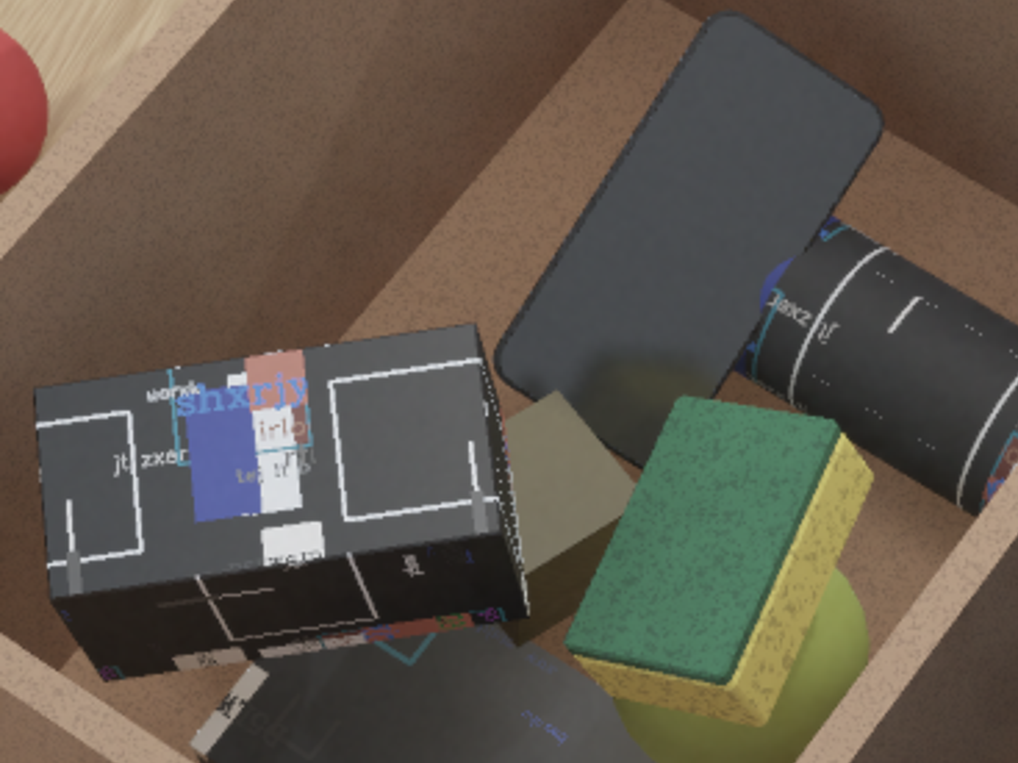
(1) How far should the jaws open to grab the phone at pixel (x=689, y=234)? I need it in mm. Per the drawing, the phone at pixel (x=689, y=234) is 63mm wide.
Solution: 63
